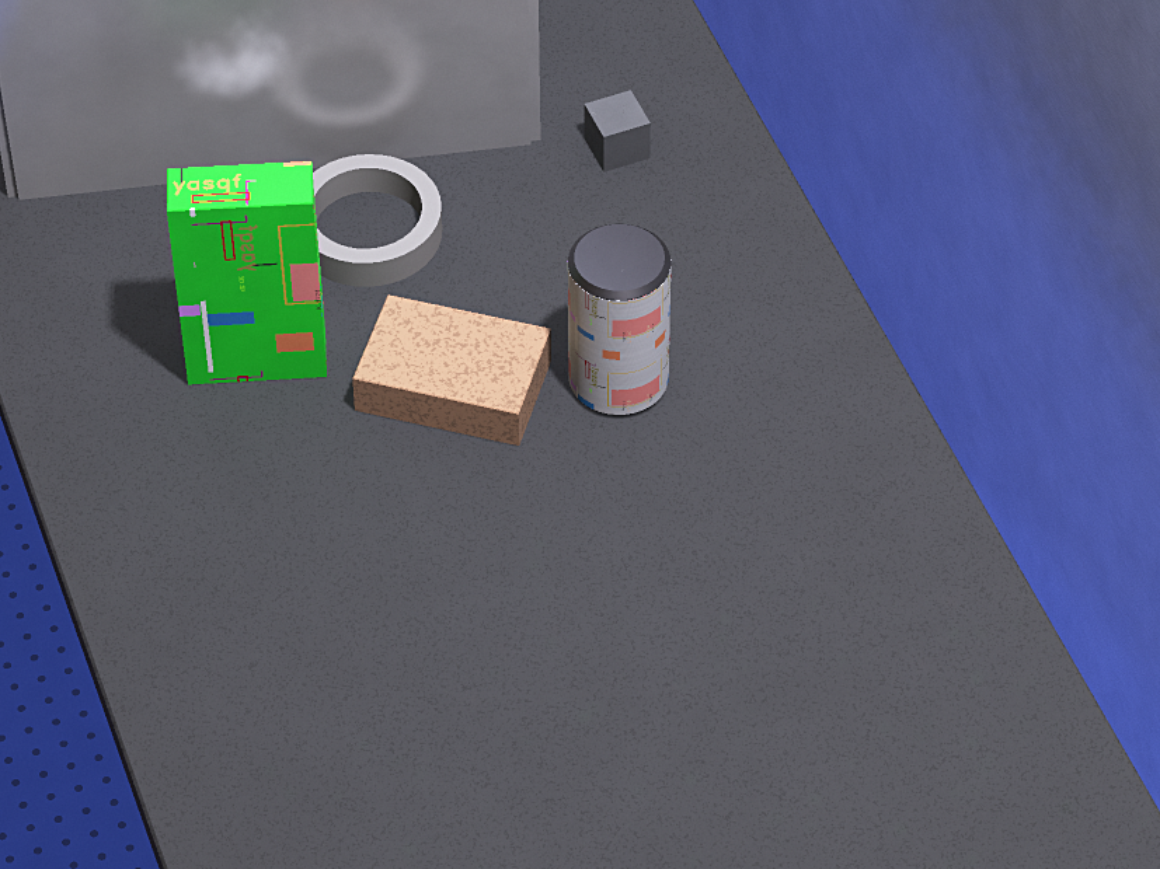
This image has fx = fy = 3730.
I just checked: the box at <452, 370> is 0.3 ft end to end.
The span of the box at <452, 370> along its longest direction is 0.3 ft.
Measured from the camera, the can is 6.1 ft away.
